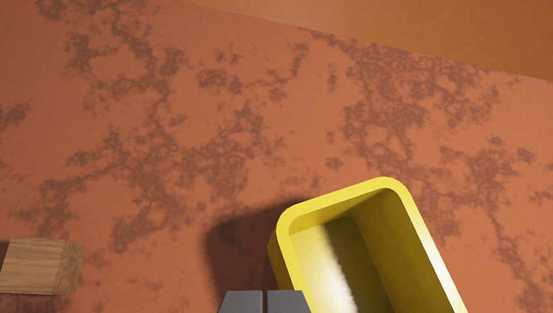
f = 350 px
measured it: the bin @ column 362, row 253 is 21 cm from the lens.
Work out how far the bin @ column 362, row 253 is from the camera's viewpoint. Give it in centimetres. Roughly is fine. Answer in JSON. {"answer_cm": 21}
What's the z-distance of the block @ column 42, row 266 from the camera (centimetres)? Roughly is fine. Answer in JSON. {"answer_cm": 17}
